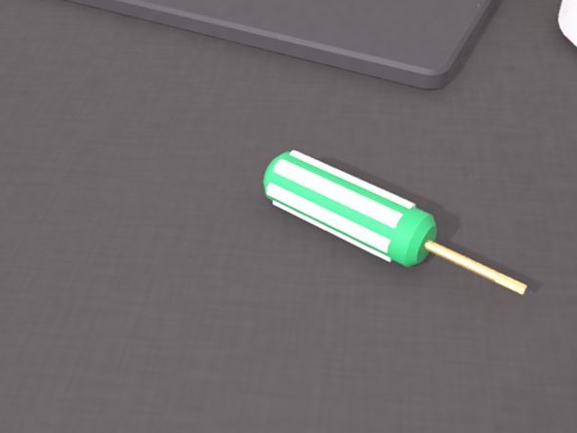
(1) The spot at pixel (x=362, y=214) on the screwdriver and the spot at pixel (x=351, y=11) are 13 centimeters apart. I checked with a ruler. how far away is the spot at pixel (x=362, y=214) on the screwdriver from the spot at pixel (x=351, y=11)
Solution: It's 13 centimeters.
